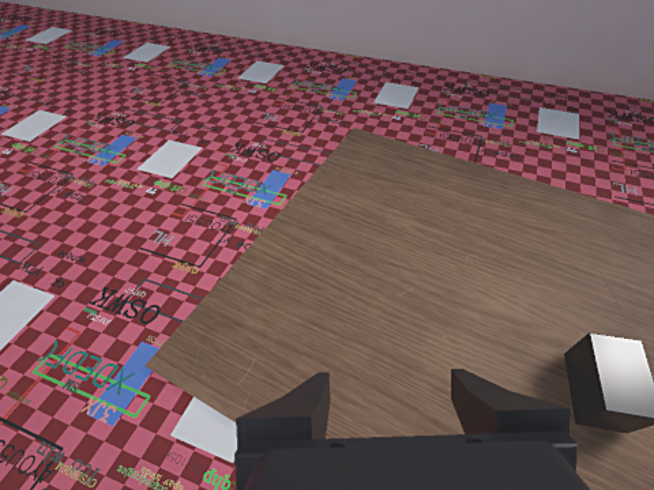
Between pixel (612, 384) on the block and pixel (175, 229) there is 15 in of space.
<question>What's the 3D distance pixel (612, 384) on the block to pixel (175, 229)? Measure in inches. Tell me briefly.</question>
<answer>Between pixel (612, 384) on the block and pixel (175, 229), the distance is 15 in.</answer>
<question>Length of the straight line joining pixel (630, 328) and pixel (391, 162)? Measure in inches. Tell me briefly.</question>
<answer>Pixel (630, 328) and pixel (391, 162) are 11 in apart.</answer>
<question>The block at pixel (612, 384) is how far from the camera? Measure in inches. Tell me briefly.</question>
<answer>The depth of the block at pixel (612, 384) is 8 in.</answer>
